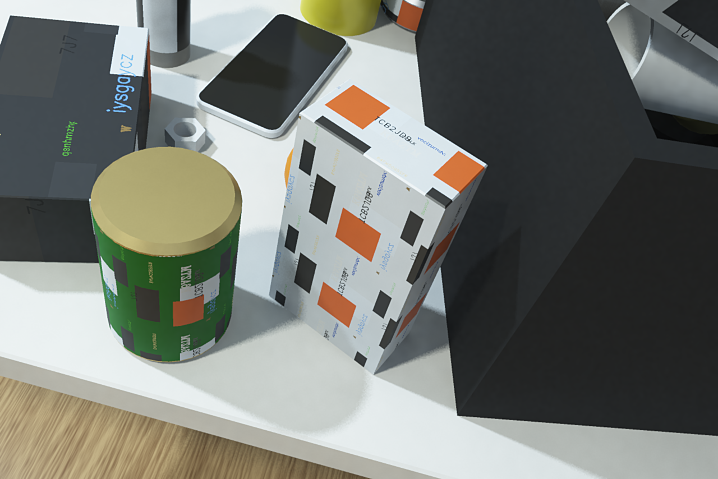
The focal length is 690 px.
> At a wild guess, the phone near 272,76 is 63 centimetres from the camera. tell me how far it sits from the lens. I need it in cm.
about 58.3 cm
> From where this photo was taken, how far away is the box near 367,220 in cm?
about 34.9 cm
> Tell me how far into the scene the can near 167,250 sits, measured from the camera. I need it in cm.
about 32.6 cm
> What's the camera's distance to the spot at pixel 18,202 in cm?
about 39.1 cm
